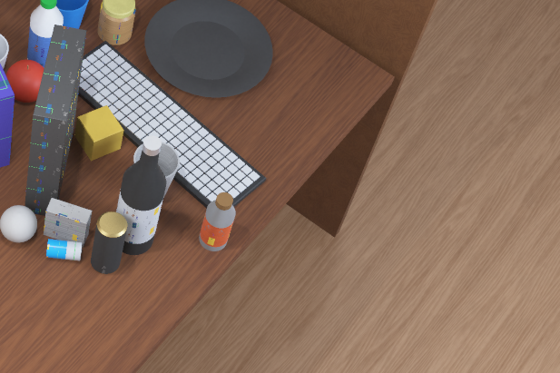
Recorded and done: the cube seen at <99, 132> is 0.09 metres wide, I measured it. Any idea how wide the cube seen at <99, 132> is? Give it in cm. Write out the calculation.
Physical size = 9.0 cm (given)
There's nothing to calculate: the width is 9.0 cm.
